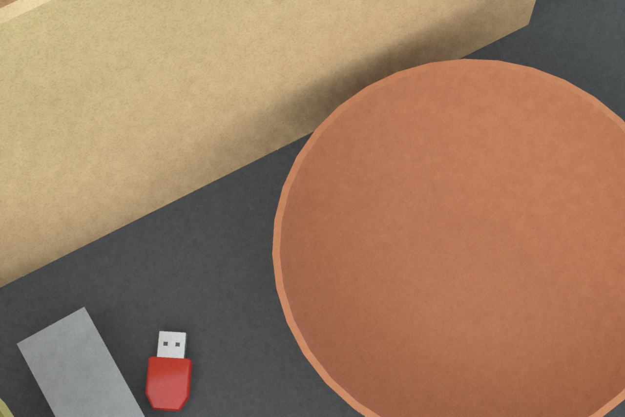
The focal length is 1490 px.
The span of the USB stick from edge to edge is 19mm.
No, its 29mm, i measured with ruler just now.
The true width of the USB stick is 29mm.
